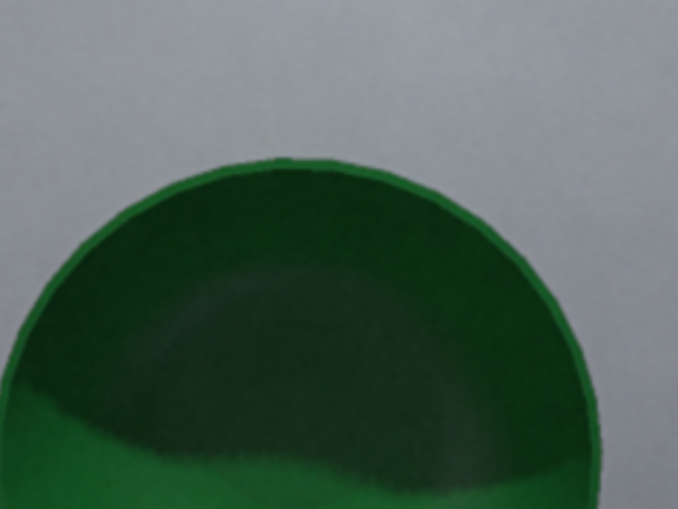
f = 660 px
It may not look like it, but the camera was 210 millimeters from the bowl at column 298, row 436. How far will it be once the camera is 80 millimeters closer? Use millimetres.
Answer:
130
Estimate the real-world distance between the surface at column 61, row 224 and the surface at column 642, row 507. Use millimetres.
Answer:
212
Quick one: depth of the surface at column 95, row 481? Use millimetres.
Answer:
187
